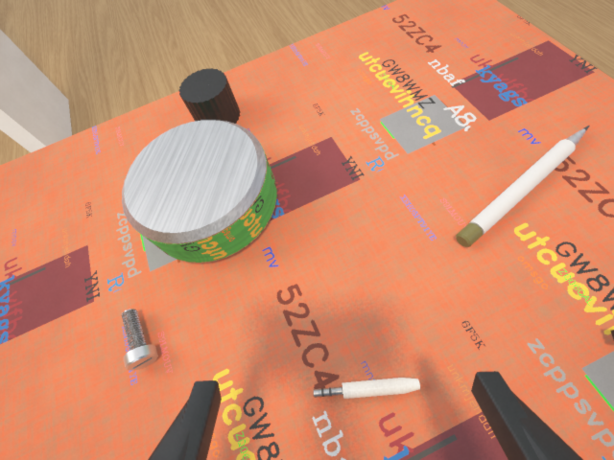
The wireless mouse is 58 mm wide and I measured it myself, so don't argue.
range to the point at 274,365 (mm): 164
